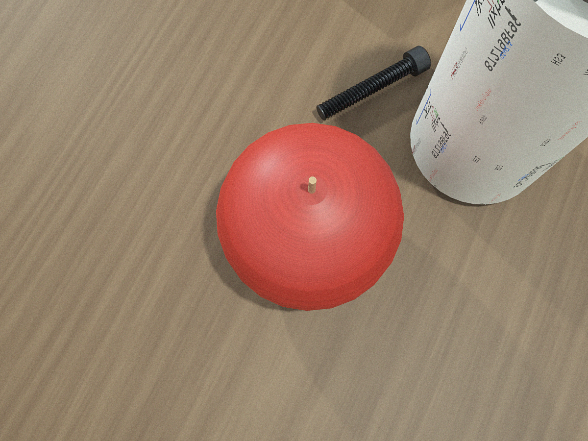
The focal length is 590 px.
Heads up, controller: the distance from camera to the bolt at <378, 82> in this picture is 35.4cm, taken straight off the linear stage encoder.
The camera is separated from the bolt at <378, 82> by 35.4cm.
